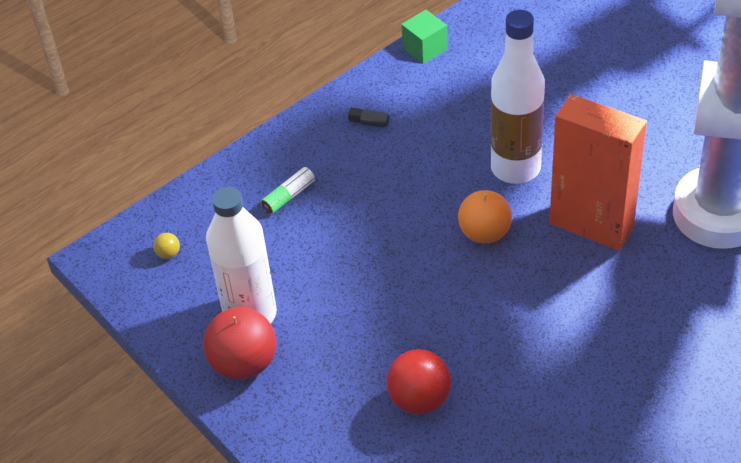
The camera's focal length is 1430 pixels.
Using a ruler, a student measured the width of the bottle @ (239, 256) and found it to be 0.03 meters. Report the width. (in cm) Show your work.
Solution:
True size: about 3.0 cm (from the question)
So the width is 3.0 cm.
